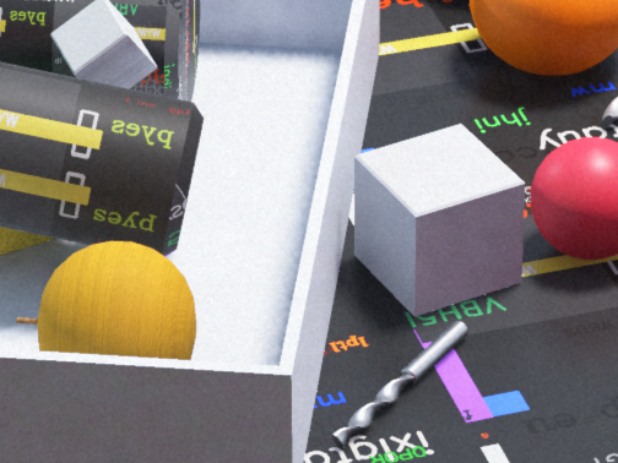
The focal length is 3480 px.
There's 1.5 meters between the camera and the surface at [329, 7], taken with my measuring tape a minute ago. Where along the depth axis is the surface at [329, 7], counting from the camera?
1.5 meters
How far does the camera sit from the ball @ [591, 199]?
1.35 meters
